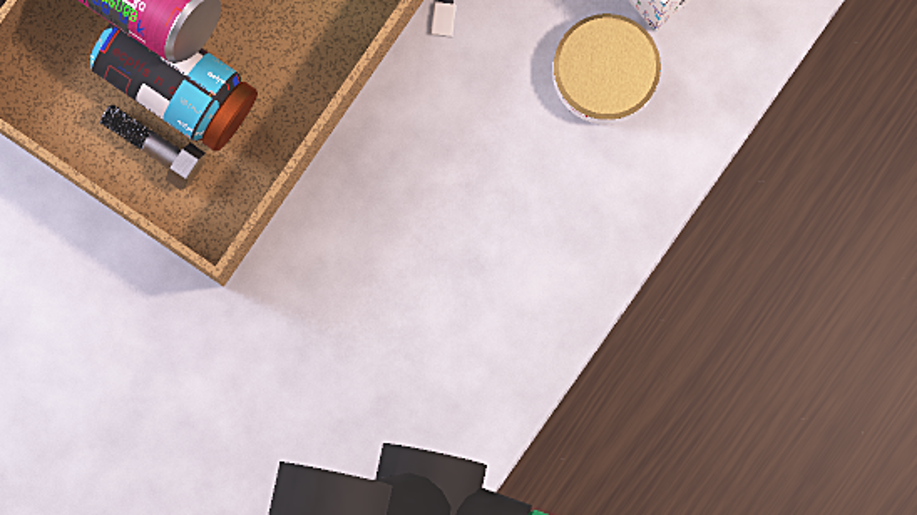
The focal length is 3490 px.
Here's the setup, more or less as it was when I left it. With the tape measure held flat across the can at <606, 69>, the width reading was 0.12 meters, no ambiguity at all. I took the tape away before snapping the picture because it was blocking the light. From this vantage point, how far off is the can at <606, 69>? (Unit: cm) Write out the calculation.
True size = 12.0 cm (your figure)
Opposite edges: (553, 68), (660, 68)
Apparent size = 660 - 553 = 107 px
Distance from the camera = focal length * true size / apparent size = 3490 * 12.0 / 107 = 391.4 cm
